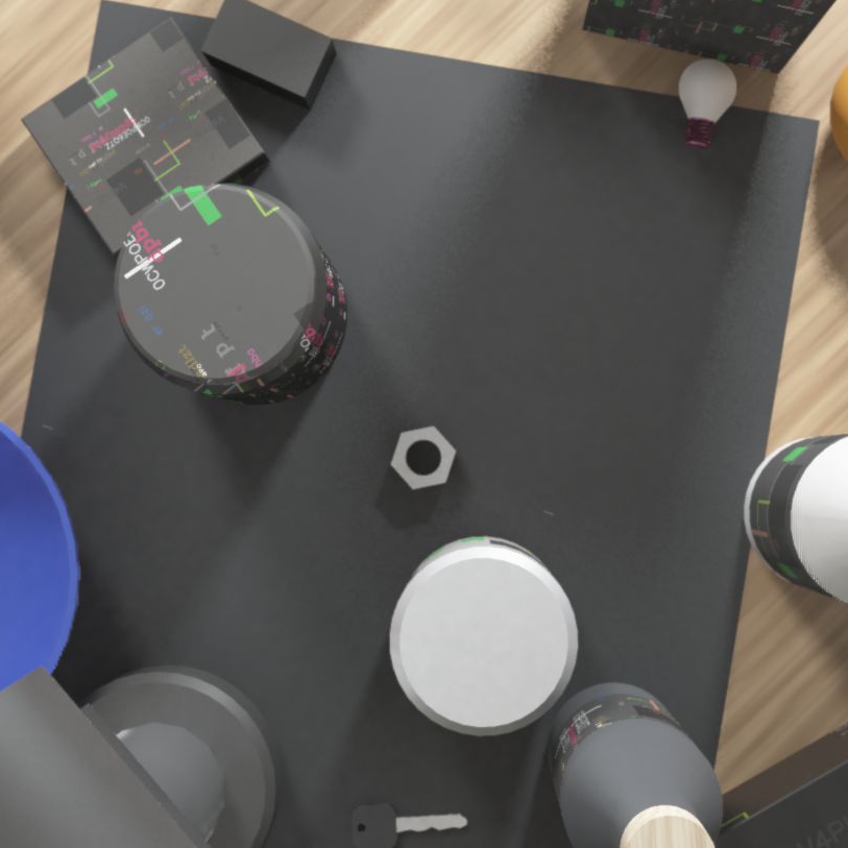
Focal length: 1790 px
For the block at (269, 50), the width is 3.3 cm.
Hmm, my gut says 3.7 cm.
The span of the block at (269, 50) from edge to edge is 3.3 cm.
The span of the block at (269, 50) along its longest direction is 5.4 cm.
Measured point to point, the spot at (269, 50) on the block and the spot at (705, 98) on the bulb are 19.5 cm apart.
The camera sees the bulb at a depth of 80 cm.
